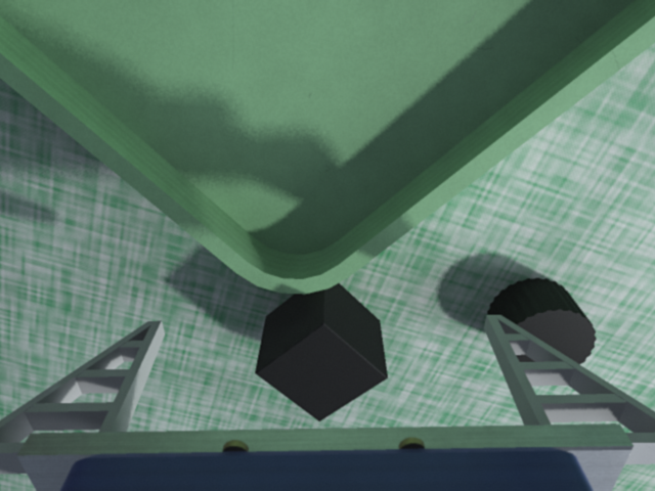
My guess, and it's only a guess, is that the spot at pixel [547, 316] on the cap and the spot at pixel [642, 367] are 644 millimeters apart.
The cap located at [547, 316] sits 155 millimeters from the camera.
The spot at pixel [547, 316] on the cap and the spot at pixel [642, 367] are 69 millimeters apart.
